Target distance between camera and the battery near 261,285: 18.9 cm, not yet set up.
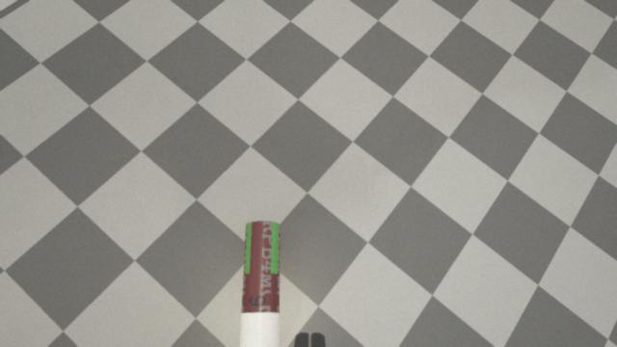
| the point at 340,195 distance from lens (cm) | 22.6 |
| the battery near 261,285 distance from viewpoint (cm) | 18.6 |
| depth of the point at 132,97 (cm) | 23.5 |
